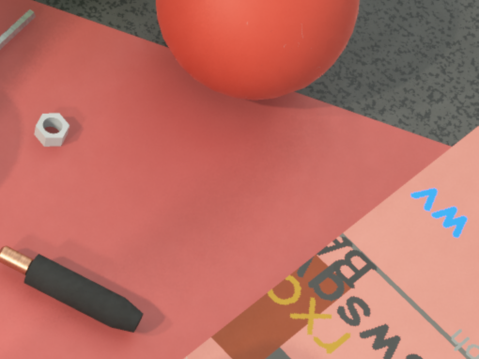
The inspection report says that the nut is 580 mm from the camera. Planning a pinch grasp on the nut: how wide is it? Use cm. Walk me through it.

Depth ≈ 58.0 cm (your figure)
Edges: (35, 130), (68, 130)
Size in the image = 68 − 35 = 33 px
Focal length ≈ 1350 px
True size = depth × size in the image ÷ focal length = 58.0 × 33 ÷ 1350 = 1.4 cm
